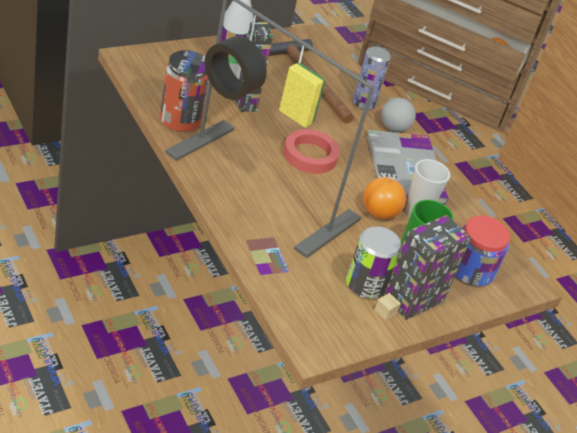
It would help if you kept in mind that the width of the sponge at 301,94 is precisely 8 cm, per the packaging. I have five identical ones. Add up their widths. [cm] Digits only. 40
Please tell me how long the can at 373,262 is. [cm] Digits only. 15
